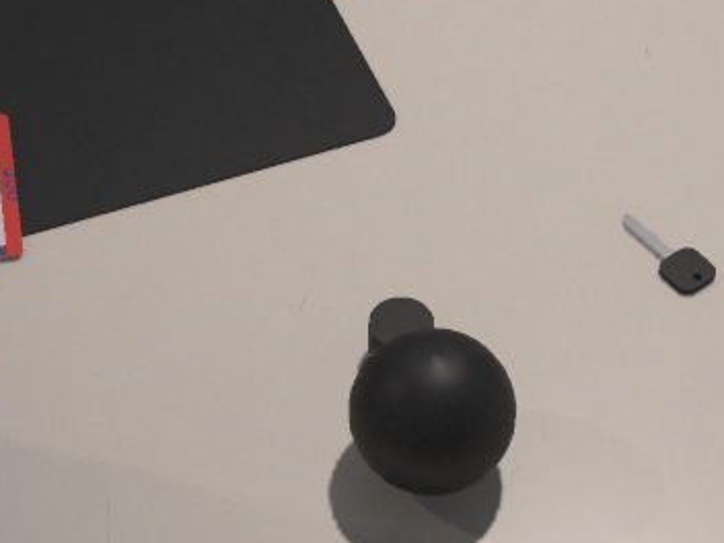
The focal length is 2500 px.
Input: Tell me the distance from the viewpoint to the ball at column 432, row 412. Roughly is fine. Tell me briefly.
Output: Estimated at 0.96 metres.
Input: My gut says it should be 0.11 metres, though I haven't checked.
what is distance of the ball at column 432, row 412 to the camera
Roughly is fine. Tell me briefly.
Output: 0.96 metres from the camera.
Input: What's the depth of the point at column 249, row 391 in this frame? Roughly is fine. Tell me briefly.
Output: Roughly 1.04 metres from the viewpoint.
